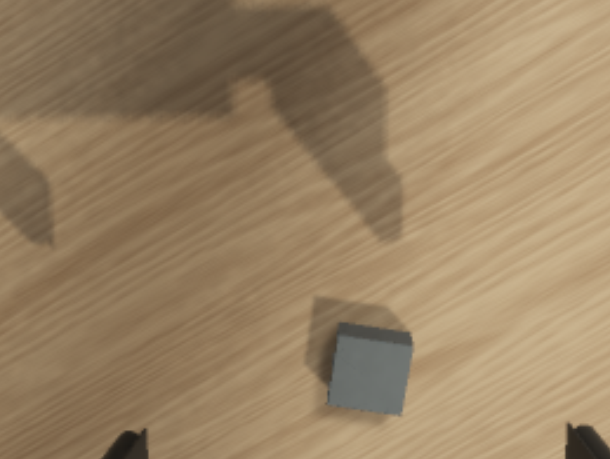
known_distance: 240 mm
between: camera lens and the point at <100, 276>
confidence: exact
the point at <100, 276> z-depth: 240 mm
